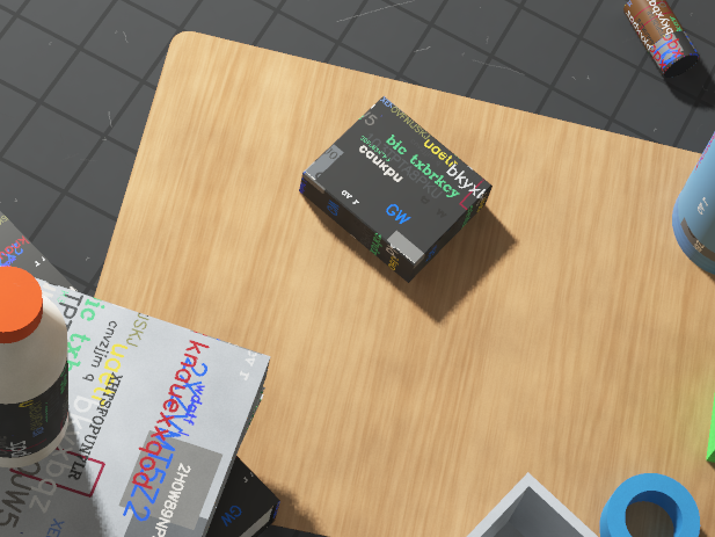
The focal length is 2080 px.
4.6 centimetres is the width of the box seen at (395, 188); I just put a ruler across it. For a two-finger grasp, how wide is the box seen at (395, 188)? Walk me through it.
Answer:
Actual size ≈ 4.6 cm (your figure)
So the width is 4.6 cm.
